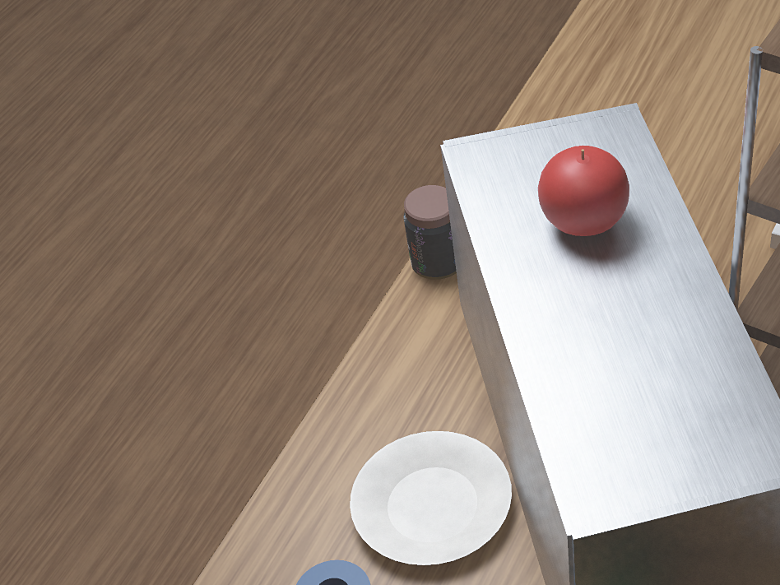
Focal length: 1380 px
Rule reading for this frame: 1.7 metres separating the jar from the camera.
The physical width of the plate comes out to 0.18 metres.
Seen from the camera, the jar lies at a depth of 1.7 metres.
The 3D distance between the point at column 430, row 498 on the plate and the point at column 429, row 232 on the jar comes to 0.35 metres.
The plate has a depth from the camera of 1.54 metres.
